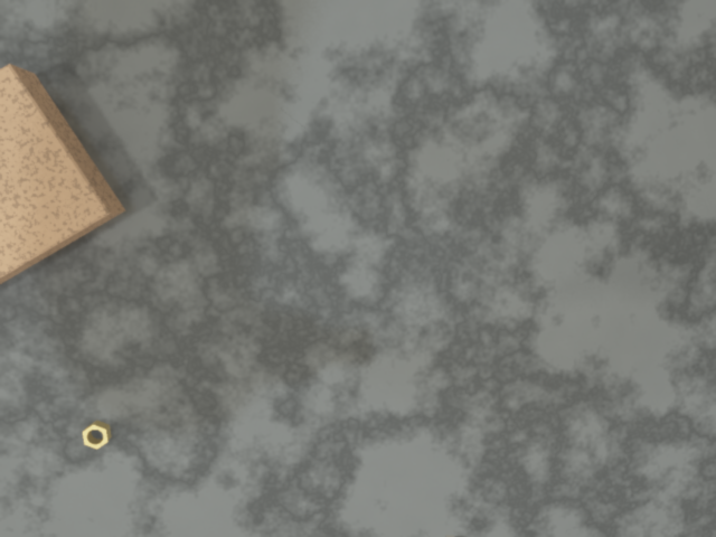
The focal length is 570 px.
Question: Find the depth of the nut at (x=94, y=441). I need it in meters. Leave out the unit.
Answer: 0.245

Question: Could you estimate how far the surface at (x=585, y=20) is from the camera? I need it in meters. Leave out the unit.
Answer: 0.241

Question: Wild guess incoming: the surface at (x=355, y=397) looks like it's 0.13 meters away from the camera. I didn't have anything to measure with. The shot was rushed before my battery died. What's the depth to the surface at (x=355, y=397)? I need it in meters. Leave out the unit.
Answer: 0.257

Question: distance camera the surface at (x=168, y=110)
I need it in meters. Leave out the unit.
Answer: 0.23

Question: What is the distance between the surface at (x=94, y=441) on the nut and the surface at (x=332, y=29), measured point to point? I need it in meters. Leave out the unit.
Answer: 0.201

